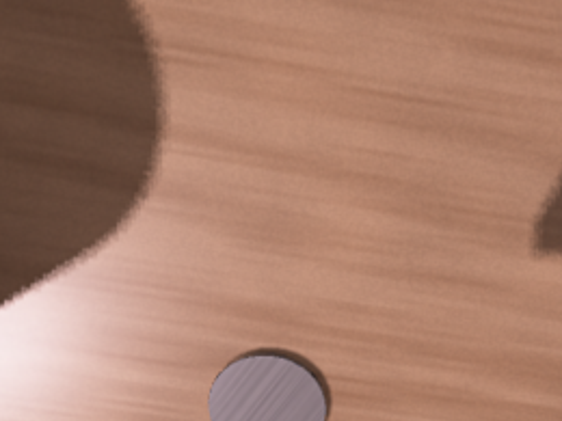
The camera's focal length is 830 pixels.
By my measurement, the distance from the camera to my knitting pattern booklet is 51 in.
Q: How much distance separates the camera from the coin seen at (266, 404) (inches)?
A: 7 in
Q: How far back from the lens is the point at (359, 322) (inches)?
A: 6.8 in
